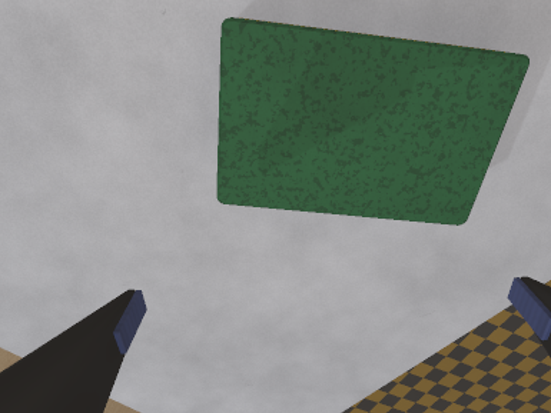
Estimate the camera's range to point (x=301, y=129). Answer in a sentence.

Along the camera's viewing axis, point (x=301, y=129) is 11.9 cm out.

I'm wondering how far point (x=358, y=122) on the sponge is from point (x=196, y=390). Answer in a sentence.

A straight line from point (x=358, y=122) on the sponge to point (x=196, y=390) would be 20 cm long.

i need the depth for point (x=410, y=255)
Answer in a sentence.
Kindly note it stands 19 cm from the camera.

Point (x=410, y=255) has a depth from the camera of 19 cm.

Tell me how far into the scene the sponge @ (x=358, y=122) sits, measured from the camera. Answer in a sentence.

Relative to the camera, the sponge @ (x=358, y=122) sits at a depth of 12.7 cm.

